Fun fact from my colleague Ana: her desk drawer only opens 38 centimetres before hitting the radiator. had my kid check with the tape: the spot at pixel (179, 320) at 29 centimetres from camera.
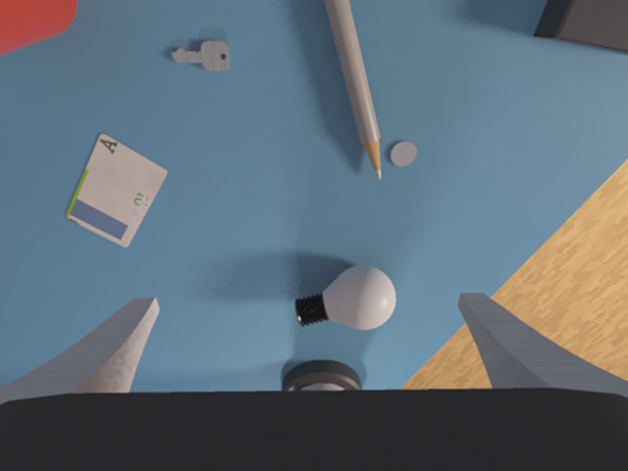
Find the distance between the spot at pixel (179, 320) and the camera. 29 centimetres.
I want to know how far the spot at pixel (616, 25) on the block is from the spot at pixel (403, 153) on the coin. Approximately 11.1 centimetres.
